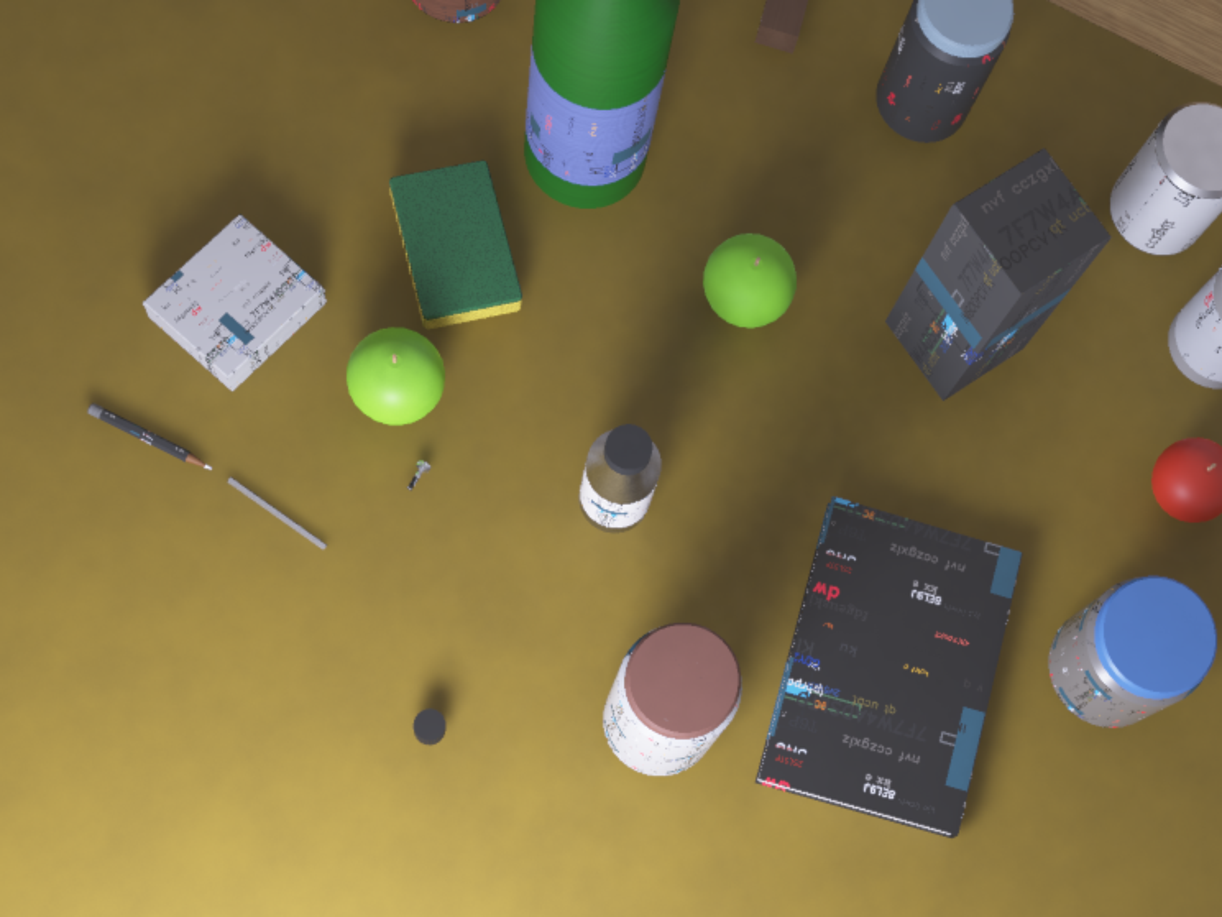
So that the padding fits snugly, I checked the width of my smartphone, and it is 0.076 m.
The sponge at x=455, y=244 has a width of 0.07 m.
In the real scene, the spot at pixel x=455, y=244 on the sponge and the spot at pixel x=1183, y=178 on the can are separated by 0.51 m, point to point.
